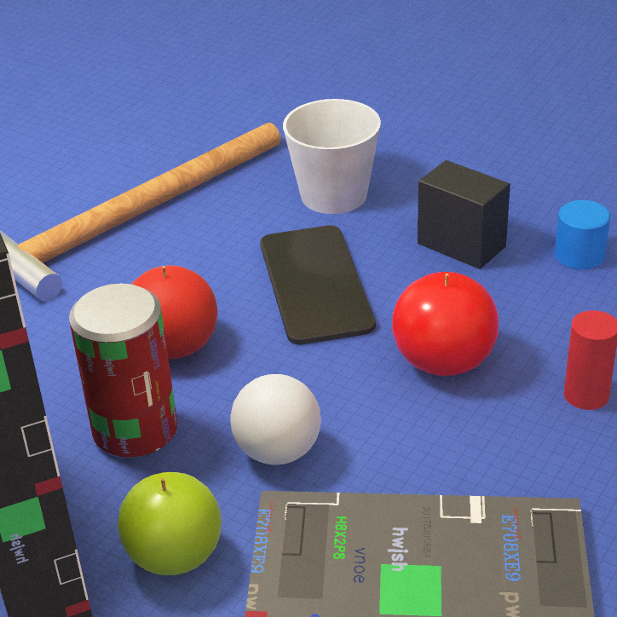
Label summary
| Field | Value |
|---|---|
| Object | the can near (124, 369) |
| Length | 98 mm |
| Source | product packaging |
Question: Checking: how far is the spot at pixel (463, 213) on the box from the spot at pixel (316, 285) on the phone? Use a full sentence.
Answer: The 3D distance between the spot at pixel (463, 213) on the box and the spot at pixel (316, 285) on the phone comes to 104 mm.

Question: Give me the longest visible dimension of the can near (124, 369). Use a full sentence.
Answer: Along its longest axis, the can near (124, 369) measures 98 mm.

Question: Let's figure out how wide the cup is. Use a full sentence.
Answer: In reality, the cup is 59 mm wide.

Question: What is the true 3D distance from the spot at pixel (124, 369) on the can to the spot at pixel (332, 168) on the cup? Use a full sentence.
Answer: Measured in 3D, the distance from the spot at pixel (124, 369) on the can to the spot at pixel (332, 168) on the cup is 258 mm.

